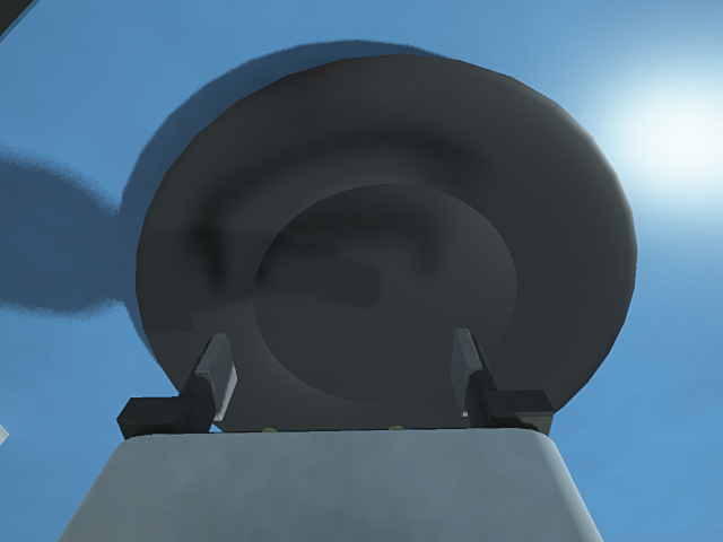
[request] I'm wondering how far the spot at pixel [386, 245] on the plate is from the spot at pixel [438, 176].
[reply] Approx. 3.6cm.
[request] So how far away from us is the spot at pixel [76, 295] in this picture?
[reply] Approx. 18.8cm.
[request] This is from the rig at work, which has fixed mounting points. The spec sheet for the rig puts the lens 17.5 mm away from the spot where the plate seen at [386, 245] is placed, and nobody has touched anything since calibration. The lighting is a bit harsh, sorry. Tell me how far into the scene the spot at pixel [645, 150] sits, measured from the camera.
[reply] Approx. 16.3cm.
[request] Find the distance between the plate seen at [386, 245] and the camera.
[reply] About 17.5cm, going by the photo. Is 17.5 mm a typo?
